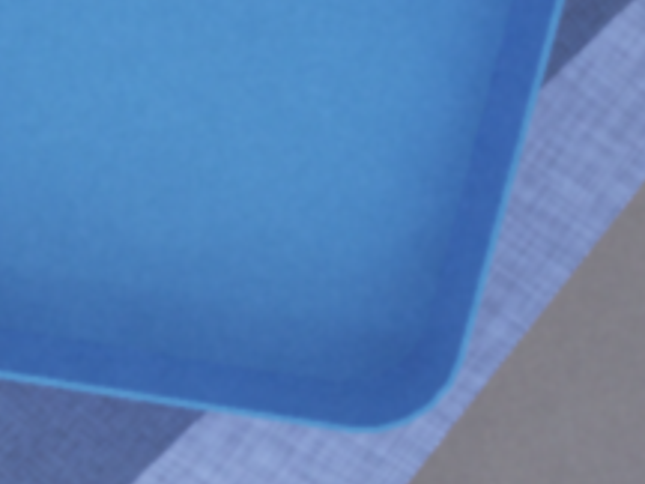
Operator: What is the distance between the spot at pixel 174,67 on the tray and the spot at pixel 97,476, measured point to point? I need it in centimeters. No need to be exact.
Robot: about 20 centimeters
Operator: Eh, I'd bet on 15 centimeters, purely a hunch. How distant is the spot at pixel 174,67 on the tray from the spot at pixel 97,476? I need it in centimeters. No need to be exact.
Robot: about 20 centimeters
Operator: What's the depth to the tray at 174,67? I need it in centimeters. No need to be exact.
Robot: about 41 centimeters
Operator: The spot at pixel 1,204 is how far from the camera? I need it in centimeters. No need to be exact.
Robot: about 41 centimeters
